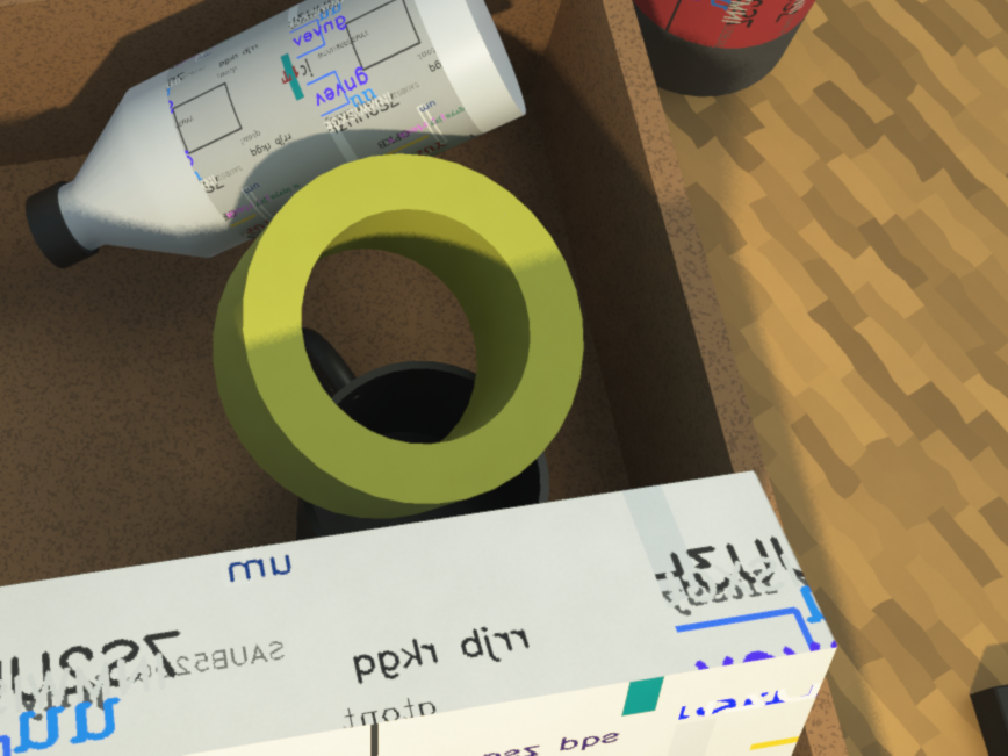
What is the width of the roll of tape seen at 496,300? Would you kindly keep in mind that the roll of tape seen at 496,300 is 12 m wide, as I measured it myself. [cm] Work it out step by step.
12 m can't be right, so I'll go by the picture.
Depth ≈ 49.0 cm
Edges: (219, 393), (570, 276)
Size in pixels = √((570 - 219)² + (393 - 276)²) = 370 px
Focal length ≈ 1500 px
Real size = depth · size in pixels / focal length = 49.0 · 370 / 1500 = 12.1 cm
